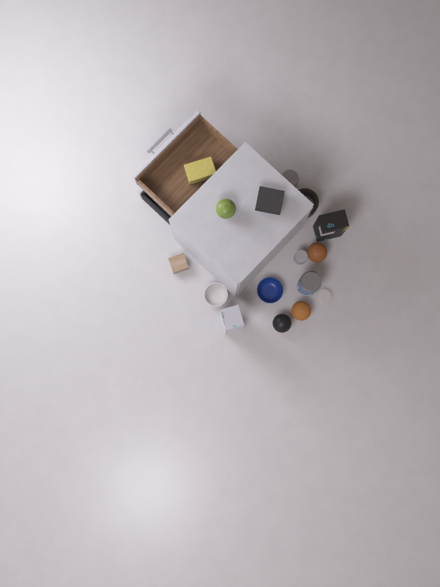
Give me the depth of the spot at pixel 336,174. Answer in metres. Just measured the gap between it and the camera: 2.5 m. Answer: 2.5
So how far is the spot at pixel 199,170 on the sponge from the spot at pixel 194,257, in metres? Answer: 0.34
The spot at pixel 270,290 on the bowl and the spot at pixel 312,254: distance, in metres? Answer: 0.2
